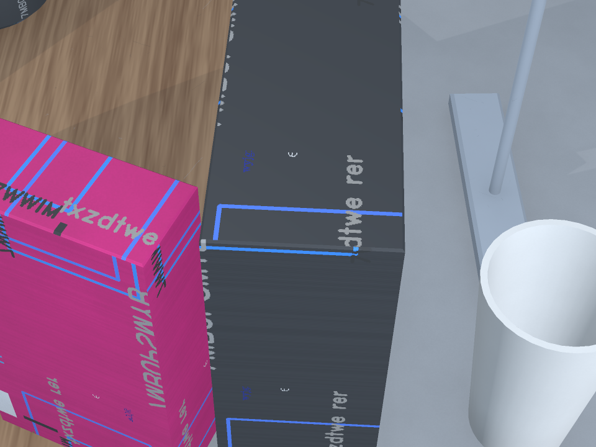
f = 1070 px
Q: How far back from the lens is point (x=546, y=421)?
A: 46.4 centimeters
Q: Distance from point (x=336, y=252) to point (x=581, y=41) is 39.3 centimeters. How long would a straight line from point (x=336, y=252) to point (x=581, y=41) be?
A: 39.3 centimeters
